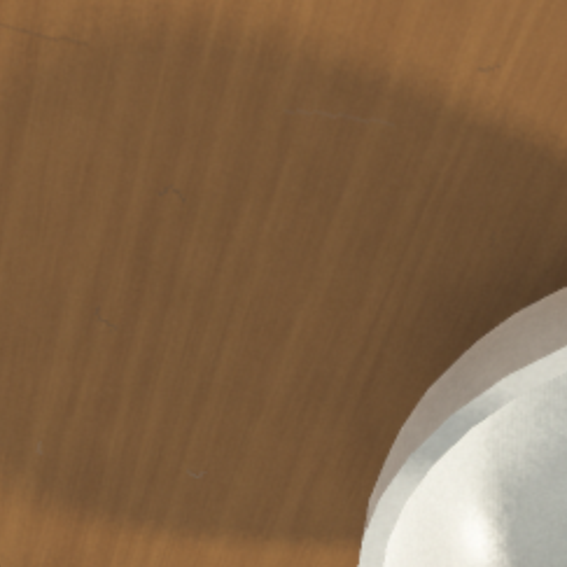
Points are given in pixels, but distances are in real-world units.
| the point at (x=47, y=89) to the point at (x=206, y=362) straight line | 0.045 meters |
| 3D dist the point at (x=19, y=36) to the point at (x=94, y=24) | 0.009 meters |
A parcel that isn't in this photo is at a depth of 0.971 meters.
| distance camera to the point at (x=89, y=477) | 0.149 meters |
